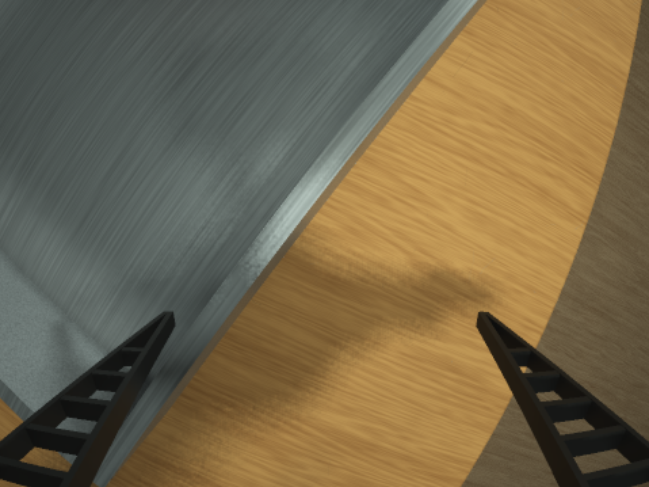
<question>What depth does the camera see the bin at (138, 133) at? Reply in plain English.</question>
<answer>The bin at (138, 133) sits about 19 centimeters away.</answer>
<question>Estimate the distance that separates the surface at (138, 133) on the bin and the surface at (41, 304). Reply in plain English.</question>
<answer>About 9 centimeters.</answer>
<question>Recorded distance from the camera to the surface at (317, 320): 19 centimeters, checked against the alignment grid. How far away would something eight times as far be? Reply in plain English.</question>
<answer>Going by the figure you gave, it's 152 centimeters.</answer>
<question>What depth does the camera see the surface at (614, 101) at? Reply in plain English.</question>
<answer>Depth: 19 centimeters.</answer>
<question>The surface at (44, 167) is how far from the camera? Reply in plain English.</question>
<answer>18 centimeters from the camera.</answer>
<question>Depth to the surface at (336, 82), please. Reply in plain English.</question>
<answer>The camera is 19 centimeters from the surface at (336, 82).</answer>
